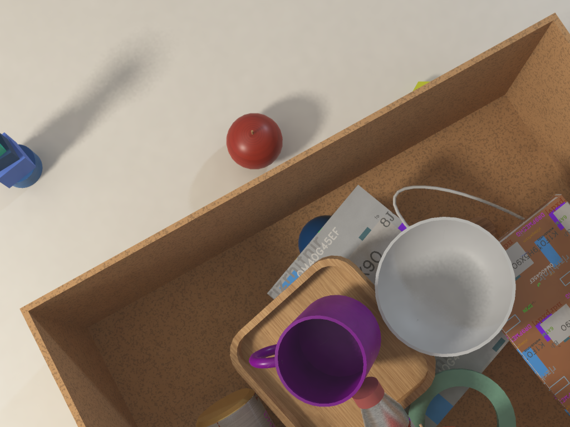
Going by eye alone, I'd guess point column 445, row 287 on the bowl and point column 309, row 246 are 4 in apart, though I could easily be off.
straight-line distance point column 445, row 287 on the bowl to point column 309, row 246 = 6.5 in
